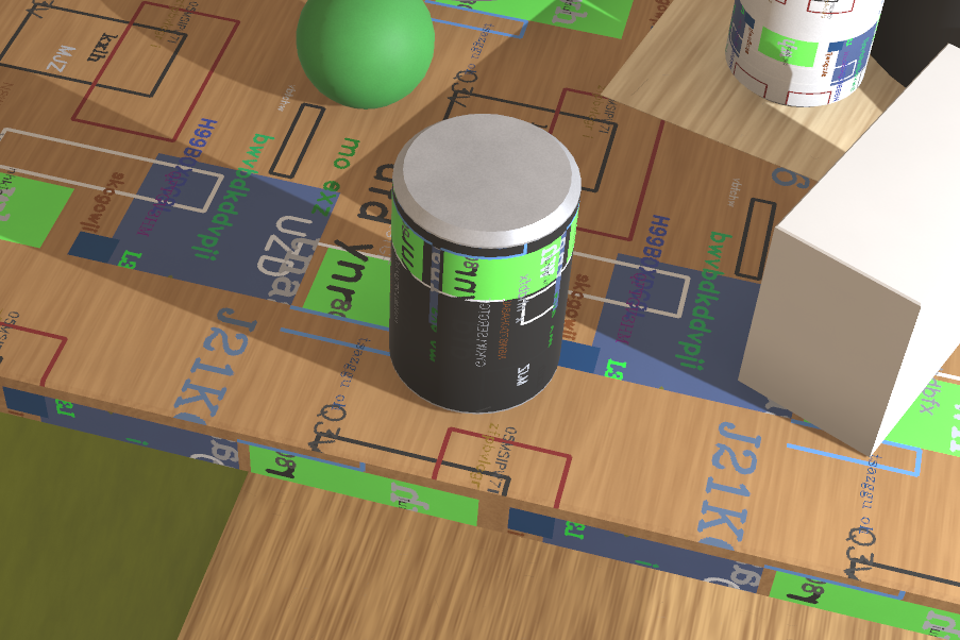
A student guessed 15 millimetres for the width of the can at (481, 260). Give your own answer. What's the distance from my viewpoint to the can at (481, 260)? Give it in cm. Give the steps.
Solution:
Real span: about 7.2 cm
Endpoints: (390, 260), (570, 267)
Span in the image = sqrt((570 - 390)^2 + (267 - 260)^2) = 180 px
Focal length: about 1830 px
Distance from the camera = focal length * real span / span in the image = 1830 * 7.2 / 180 = 73.2 cm
